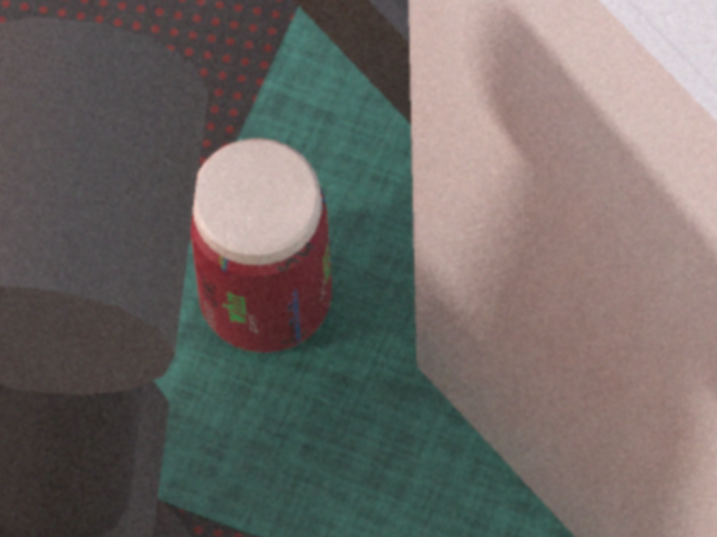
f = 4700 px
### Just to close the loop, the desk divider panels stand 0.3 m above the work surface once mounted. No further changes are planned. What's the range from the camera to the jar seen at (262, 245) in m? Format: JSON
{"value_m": 2.2}

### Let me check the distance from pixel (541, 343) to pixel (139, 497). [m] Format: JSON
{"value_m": 0.2}

